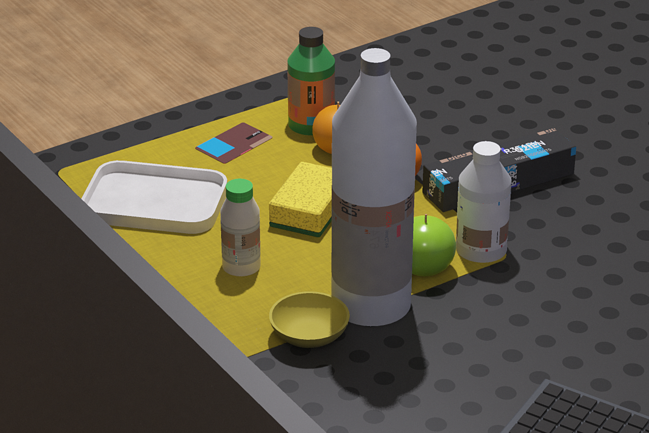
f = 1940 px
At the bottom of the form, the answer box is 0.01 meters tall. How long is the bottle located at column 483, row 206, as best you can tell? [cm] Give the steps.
Distance ≈ 218.7 cm
Opposite edges: (480, 262), (487, 141)
Size in pixels = √((487 − 480)² + (262 − 141)²) = 121 px
True size = distance × size in pixels / focal length = 218.7 × 121 / 1940 = 13.6 cm
